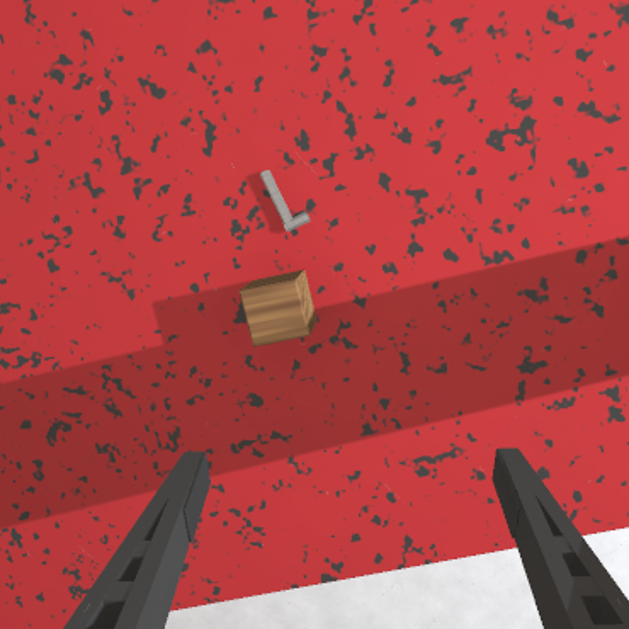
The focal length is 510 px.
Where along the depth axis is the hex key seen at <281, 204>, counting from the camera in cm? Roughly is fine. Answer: 28 centimetres
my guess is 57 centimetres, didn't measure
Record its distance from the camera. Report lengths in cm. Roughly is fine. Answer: 28 centimetres
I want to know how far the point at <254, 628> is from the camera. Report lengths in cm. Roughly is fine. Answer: 127 centimetres
